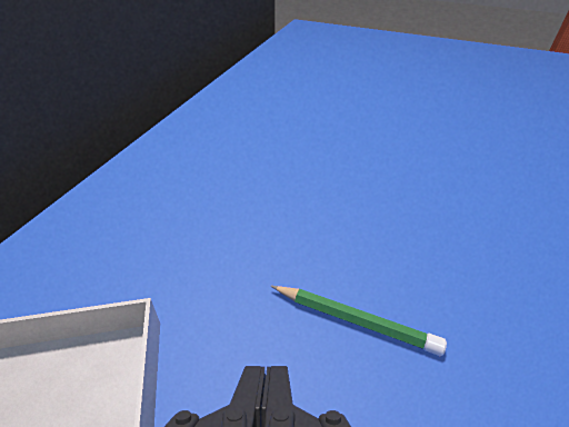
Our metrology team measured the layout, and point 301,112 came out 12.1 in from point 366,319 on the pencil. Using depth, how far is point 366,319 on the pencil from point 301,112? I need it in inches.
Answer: 12.1
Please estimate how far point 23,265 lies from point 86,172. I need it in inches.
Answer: 6.8
